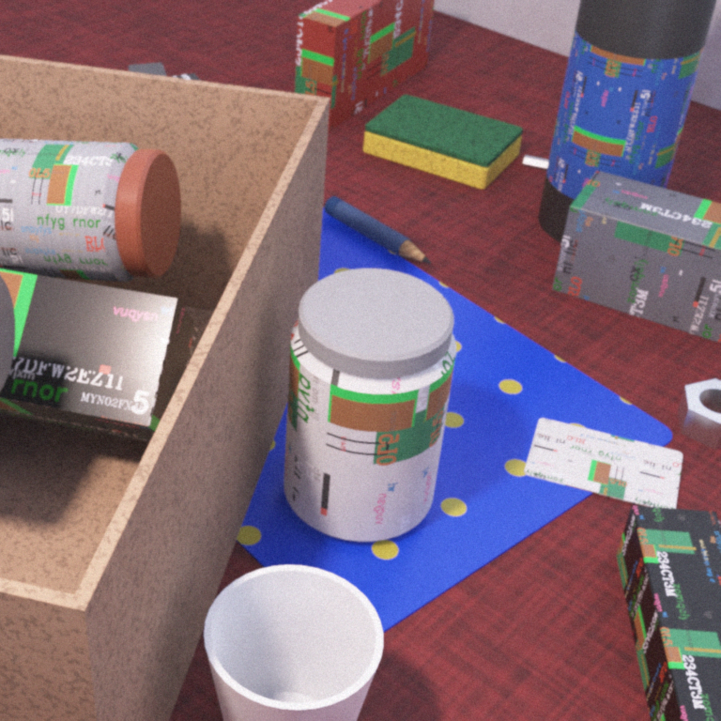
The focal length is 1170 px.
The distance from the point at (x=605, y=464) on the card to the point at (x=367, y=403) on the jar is 198 mm.
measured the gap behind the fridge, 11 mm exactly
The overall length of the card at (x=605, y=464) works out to 86 mm.
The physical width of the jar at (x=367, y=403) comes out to 82 mm.
